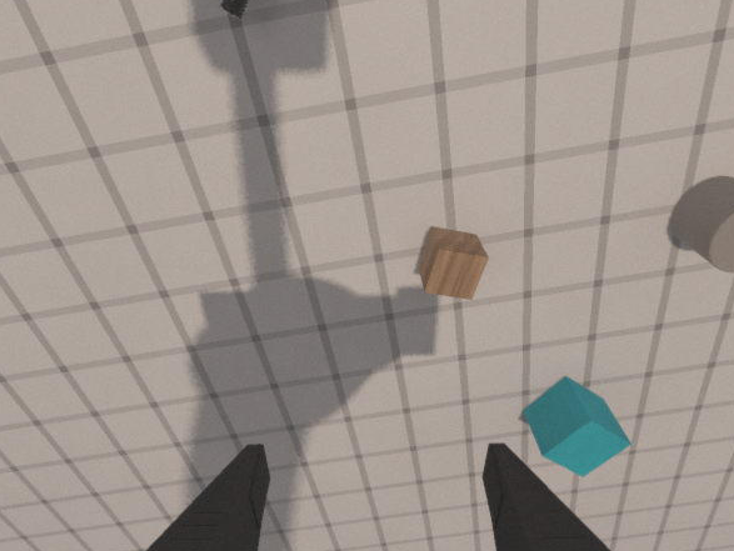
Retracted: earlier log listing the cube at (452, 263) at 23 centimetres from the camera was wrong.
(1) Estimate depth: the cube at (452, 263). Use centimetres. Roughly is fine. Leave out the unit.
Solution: 20
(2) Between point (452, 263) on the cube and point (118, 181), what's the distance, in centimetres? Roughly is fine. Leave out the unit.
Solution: 14
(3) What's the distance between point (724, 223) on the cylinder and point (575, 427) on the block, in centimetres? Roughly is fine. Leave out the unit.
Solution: 12
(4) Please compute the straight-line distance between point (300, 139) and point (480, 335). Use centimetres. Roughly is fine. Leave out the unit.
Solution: 13
